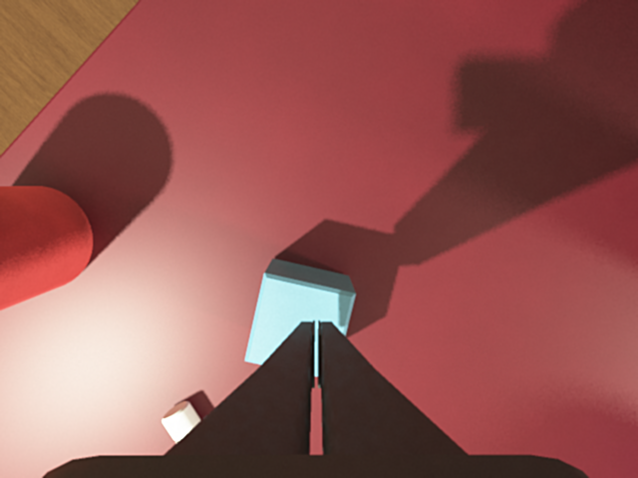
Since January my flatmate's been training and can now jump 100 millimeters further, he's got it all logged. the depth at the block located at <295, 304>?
169 millimeters

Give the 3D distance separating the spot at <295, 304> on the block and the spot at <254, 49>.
114 millimeters

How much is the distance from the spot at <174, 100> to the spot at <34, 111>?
1161 millimeters

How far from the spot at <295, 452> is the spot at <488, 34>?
195 millimeters

